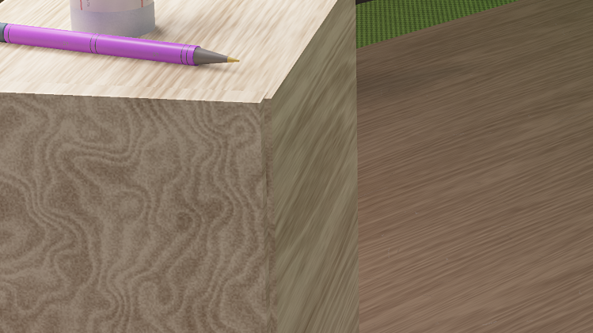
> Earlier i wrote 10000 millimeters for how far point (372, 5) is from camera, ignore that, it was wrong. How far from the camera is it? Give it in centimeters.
around 513.6 cm
